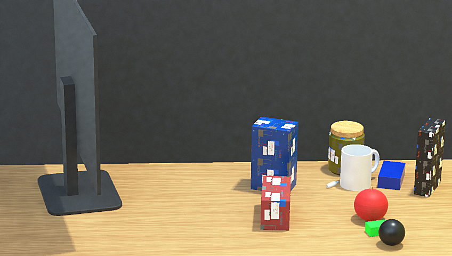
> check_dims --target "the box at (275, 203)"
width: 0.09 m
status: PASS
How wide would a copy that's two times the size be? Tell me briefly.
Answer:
That comes to 0.18 m.
